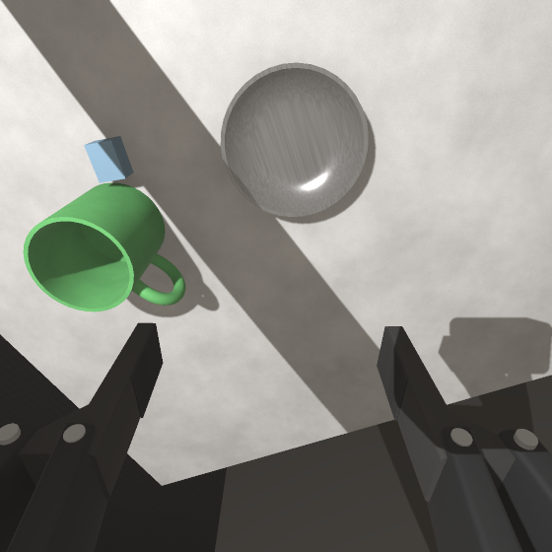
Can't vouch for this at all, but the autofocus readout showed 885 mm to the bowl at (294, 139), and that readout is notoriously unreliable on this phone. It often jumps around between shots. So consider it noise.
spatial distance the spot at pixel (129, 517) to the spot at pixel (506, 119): 2297 mm
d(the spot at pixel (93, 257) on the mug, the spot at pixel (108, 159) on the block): 91 mm
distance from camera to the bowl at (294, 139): 284 mm
